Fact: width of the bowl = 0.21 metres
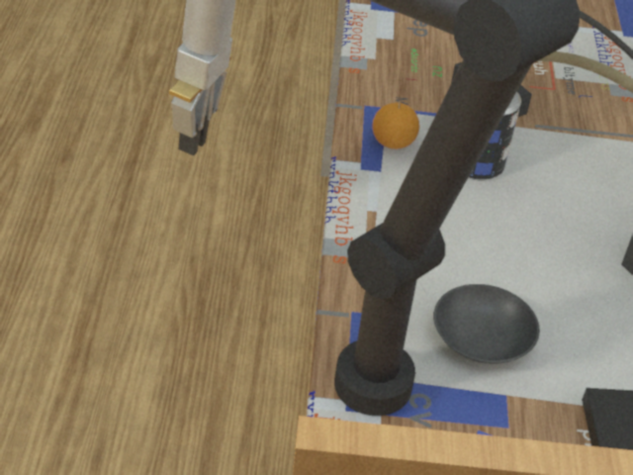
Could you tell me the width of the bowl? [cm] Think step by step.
Actual span ≈ 21.0 cm (given)
Answer: 21.0 cm
